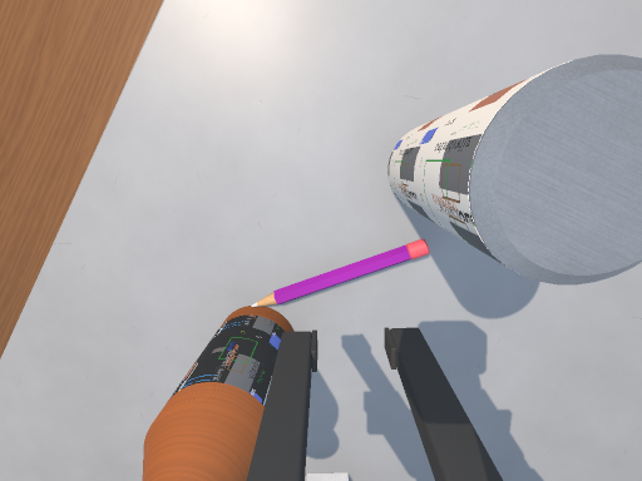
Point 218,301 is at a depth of 0.229 m.
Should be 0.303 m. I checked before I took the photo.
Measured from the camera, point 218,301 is 0.303 m away.
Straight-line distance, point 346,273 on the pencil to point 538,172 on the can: 0.193 m.
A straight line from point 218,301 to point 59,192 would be 1.327 m long.
